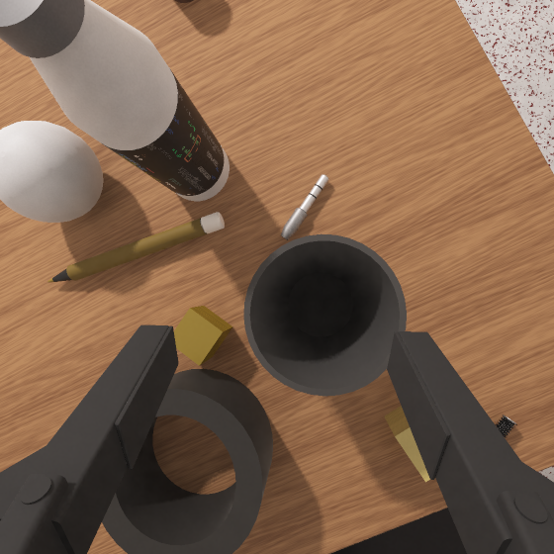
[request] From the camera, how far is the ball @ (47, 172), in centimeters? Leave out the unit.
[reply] 19.9
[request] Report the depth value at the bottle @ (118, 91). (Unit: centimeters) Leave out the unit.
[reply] 12.6
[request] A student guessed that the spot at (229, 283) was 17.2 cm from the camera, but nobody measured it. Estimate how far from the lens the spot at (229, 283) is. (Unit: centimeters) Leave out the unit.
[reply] 24.3
